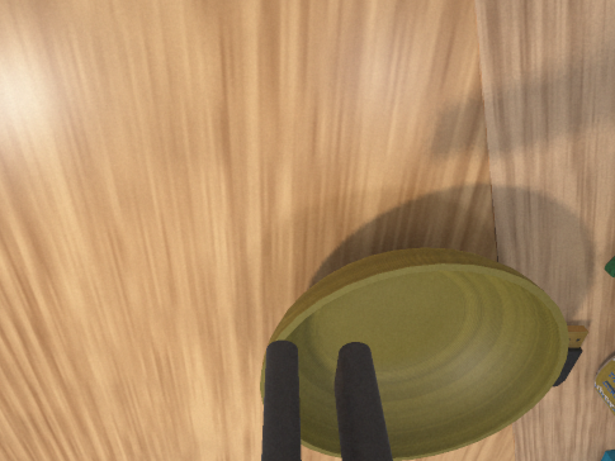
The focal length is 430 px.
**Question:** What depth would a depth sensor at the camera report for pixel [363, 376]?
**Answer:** It's roughly 9.3 centimeters from the lens.

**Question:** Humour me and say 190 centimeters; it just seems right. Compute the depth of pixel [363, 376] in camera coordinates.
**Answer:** Somewhere near 9.3 centimeters.

